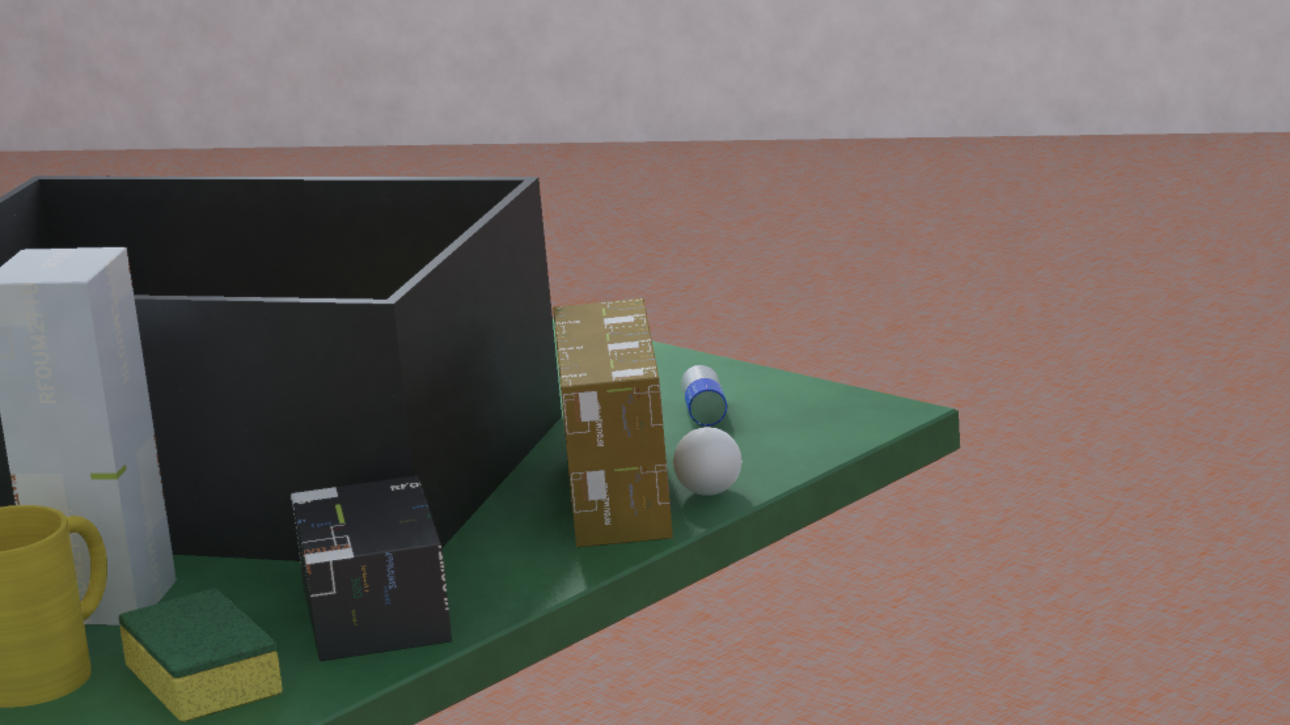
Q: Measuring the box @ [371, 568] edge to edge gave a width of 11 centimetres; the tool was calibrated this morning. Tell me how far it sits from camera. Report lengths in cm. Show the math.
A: Physical size = 11.0 cm (your figure)
Edges: (303, 577), (442, 558)
Apparent size = √((442 - 303)² + (577 - 558)²) = 140 px
Focal length ≈ 3030 px
Distance = focal length × physical size / apparent size = 3030 × 11.0 / 140 = 238.1 cm
